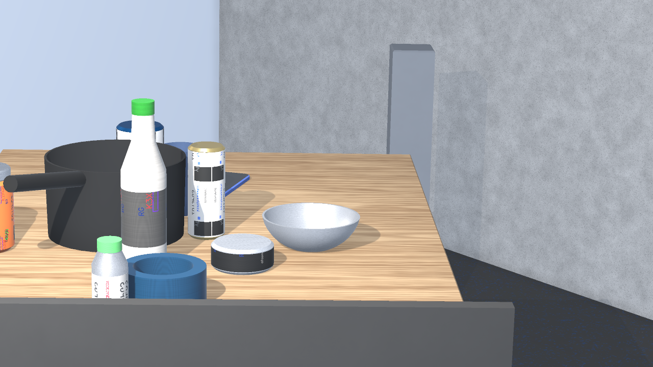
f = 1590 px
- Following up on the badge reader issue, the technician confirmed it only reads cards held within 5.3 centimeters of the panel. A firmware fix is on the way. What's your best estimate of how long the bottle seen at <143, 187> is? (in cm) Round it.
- 21 centimeters
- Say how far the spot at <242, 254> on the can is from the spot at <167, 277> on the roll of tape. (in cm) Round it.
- 18 centimeters
